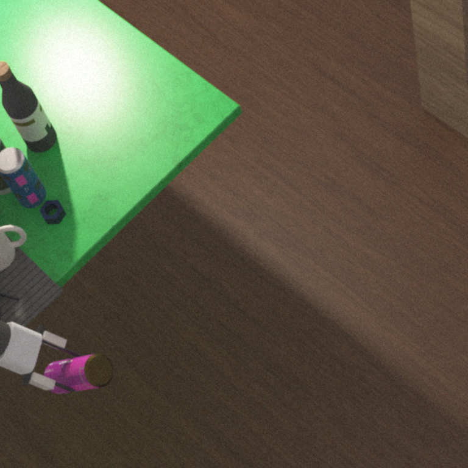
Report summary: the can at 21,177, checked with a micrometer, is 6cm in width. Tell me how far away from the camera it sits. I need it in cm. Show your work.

Real size = 6.0 cm (as stated)
Opposite edges: (8, 185), (33, 169)
Size in the image = √((33 − 8)² + (185 − 169)²) = 30 px
Focal length ≈ 1350 px
Distance = focal length × real size / size in the image = 1350 × 6.0 / 30 = 270.0 cm
